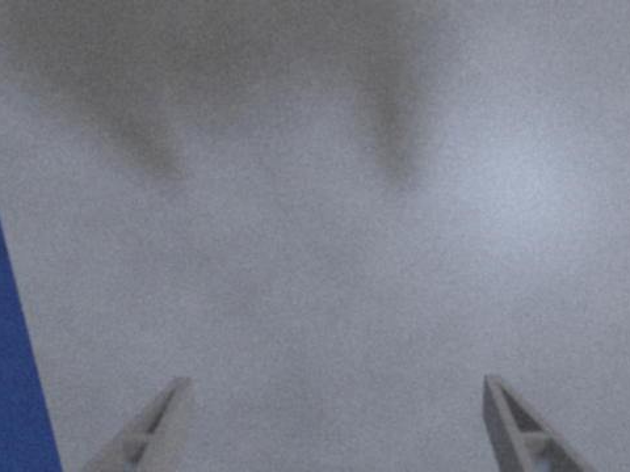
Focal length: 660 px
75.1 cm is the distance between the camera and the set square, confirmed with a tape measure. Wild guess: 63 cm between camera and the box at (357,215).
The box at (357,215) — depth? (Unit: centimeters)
18.7 cm

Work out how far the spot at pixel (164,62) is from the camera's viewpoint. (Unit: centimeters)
17.4 cm

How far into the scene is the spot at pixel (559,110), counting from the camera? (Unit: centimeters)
17.1 cm

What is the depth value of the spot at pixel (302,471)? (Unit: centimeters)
22.8 cm

